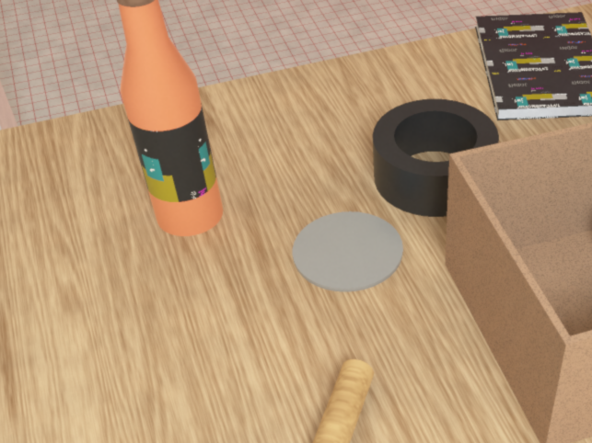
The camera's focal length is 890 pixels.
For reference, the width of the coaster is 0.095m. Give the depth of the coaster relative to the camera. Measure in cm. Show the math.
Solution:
Actual span ~ 9.5 cm (as stated)
Endpoints: (293, 251), (402, 251)
Apparent span = 402 - 293 = 109 px
Depth = focal length * actual span / apparent span = 890 * 9.5 / 109 = 77.6 cm
